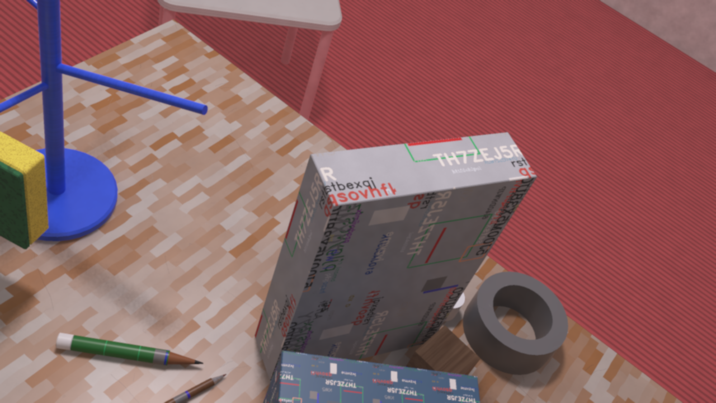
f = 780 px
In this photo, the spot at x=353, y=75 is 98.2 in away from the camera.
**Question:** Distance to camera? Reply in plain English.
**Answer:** That's 98.2 in.

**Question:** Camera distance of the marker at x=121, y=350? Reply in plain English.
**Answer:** 31.3 in.

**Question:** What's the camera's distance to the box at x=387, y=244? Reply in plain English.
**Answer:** That's 27.4 in.

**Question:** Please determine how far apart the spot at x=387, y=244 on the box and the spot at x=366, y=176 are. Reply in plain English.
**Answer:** 3.2 in

